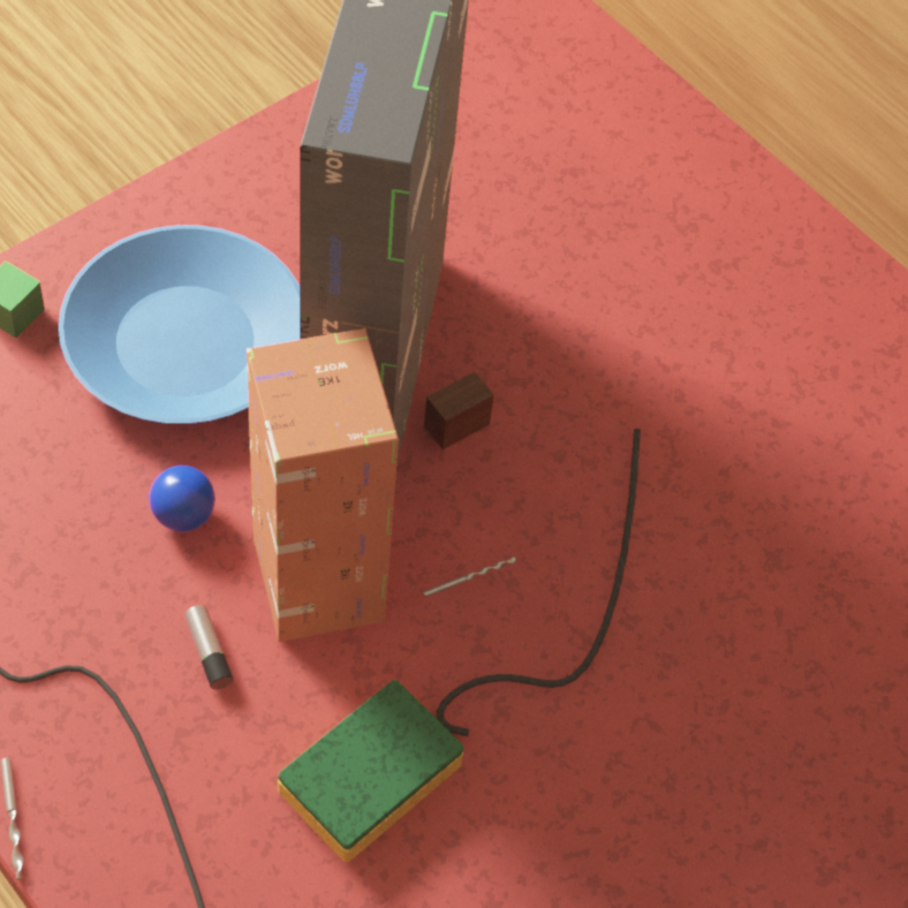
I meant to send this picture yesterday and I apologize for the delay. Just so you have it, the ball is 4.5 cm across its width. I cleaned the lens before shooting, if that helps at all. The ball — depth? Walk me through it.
Real size = 4.5 cm (as stated)
Endpoints: (152, 484), (211, 513)
Size in the image = √((211 − 152)² + (513 − 484)²) = 66 px
Focal length ≈ 1970 px
Depth = focal length × real size / size in the image = 1970 × 4.5 / 66 = 134.3 cm
